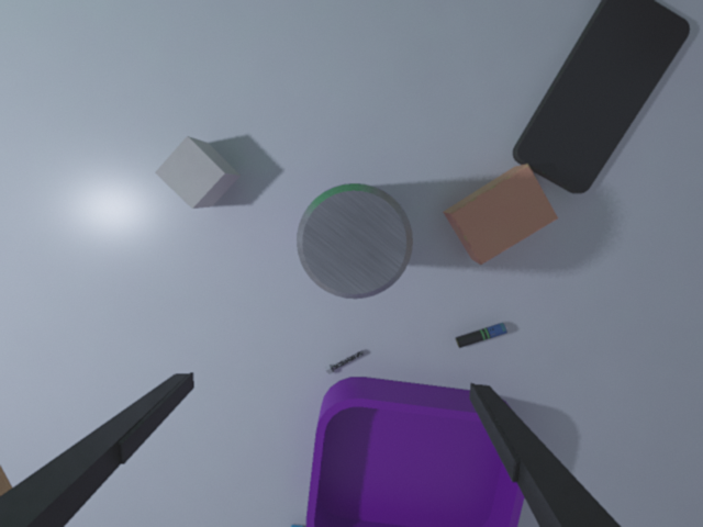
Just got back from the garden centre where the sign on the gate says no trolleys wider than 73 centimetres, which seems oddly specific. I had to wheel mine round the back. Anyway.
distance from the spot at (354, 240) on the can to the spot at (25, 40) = 33.4 centimetres
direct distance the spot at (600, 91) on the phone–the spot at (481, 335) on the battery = 21.7 centimetres
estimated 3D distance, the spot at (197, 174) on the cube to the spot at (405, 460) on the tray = 32 centimetres
